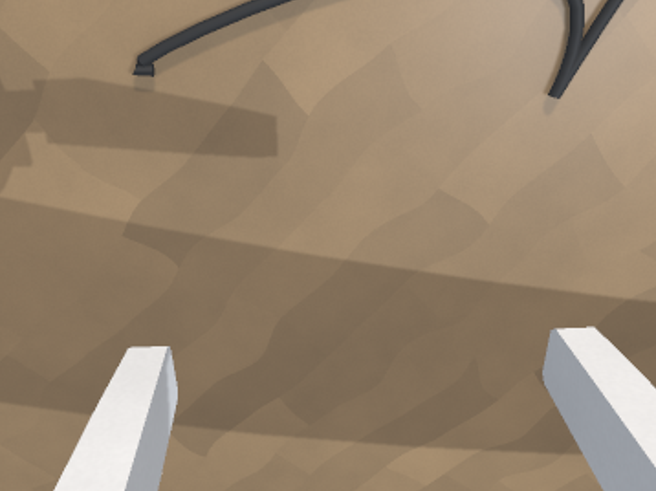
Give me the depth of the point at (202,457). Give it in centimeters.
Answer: Somewhere near 26 centimeters.
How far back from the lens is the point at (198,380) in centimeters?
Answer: Depth: 24 centimeters.
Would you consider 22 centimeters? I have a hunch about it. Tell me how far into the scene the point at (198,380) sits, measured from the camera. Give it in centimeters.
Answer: Roughly 24 centimeters.
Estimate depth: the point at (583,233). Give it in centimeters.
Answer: Its depth is about 22 centimeters.
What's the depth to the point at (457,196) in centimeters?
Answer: Roughly 21 centimeters from the viewpoint.
